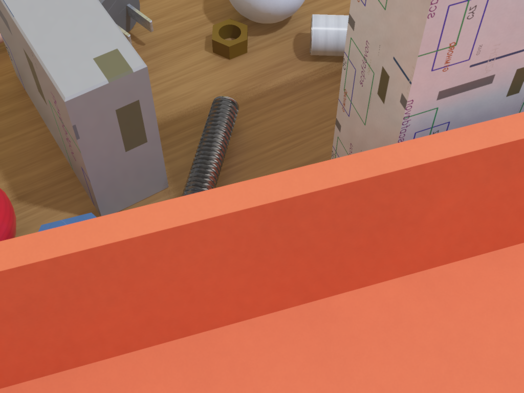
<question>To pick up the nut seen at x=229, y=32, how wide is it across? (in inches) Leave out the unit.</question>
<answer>0.6</answer>
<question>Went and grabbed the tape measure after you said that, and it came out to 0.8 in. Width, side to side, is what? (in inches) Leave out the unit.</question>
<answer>0.8</answer>
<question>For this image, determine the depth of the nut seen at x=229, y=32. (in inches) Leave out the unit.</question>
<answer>17.6</answer>
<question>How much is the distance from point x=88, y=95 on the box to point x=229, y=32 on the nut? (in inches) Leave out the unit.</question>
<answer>6.2</answer>
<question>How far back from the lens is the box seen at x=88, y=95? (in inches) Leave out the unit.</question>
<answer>12.2</answer>
